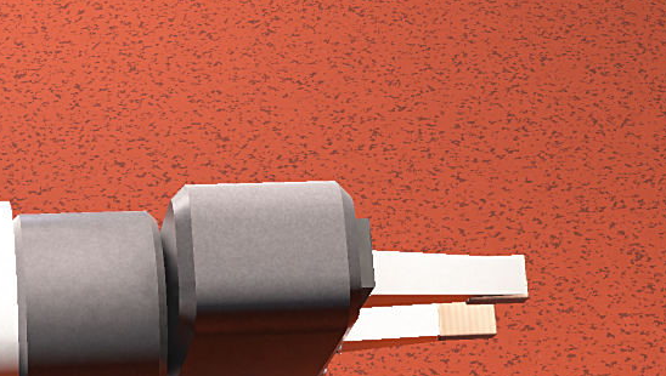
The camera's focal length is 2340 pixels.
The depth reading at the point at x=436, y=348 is 142.6 cm.
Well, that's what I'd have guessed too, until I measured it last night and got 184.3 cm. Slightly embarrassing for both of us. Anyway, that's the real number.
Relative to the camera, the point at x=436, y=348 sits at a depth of 184.3 cm.
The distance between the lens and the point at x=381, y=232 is 197.6 cm.
